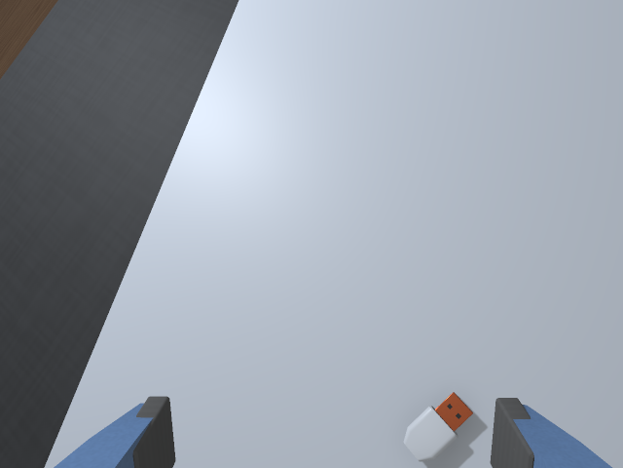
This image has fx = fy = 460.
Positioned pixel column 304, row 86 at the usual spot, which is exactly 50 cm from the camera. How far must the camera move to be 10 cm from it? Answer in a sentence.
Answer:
It works out to 40 cm.
